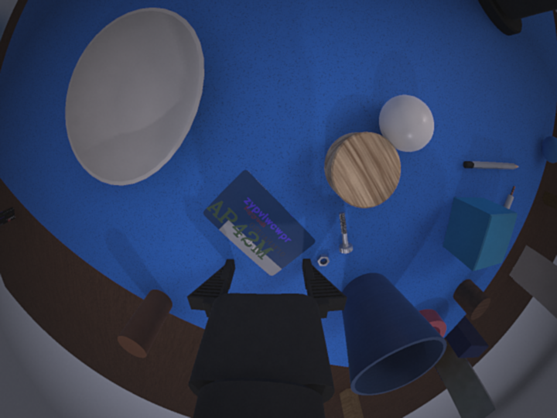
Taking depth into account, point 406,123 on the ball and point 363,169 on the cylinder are 4 centimetres apart.
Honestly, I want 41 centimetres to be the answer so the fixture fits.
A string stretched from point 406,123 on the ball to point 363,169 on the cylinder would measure 4 centimetres.
